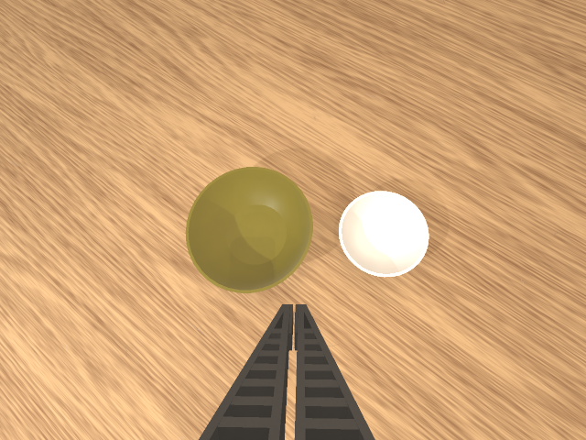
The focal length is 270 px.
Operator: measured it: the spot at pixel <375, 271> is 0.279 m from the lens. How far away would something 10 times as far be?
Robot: 2.79 m
